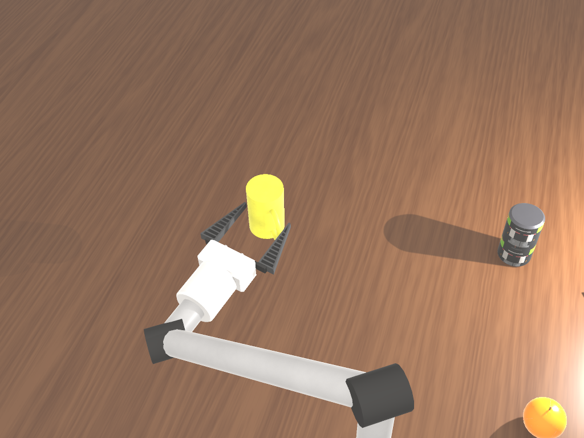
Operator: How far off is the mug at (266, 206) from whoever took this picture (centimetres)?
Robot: about 121.2 cm
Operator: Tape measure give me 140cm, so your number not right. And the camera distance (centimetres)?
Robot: 140 cm
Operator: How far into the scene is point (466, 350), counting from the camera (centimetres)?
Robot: about 143.7 cm
